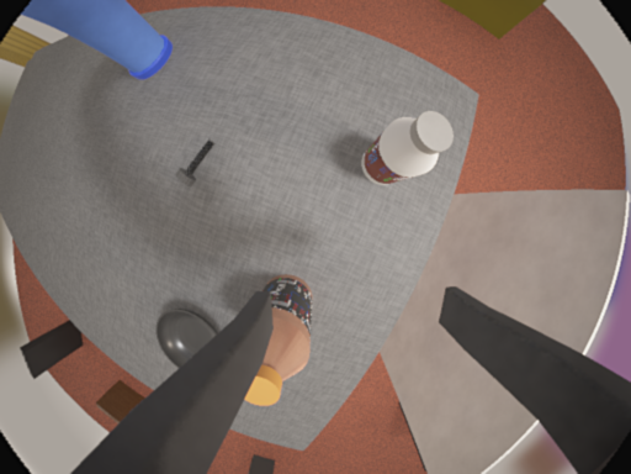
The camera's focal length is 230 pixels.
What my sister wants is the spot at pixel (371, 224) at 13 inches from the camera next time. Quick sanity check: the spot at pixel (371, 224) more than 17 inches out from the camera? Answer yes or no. No.
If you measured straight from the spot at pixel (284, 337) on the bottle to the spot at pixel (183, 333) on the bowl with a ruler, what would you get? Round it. 10 inches or so.
